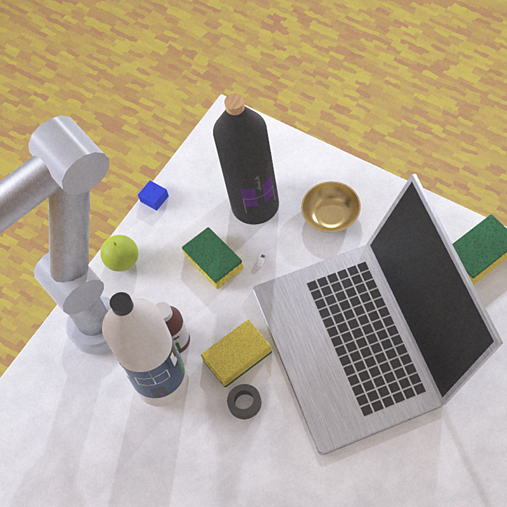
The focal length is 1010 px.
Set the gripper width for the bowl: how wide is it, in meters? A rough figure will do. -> 0.1 m
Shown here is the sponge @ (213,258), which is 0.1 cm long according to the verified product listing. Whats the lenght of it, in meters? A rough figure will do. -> About 0.1 m, going by the photo. Is 0.1 cm a typo?
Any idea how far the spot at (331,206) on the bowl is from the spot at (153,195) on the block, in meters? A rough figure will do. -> 0.3 m
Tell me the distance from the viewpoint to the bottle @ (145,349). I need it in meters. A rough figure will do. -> 1.5 m
